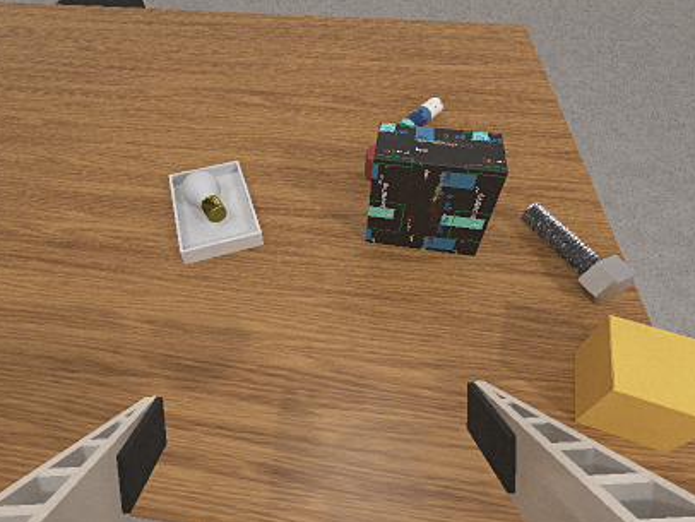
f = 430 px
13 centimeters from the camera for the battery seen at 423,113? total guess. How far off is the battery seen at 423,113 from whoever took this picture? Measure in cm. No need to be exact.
Maybe 46 centimeters.
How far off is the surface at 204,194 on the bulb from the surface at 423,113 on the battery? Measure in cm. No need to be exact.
Roughly 25 centimeters in a straight line.
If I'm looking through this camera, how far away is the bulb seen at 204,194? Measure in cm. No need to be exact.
The depth is 35 centimeters.
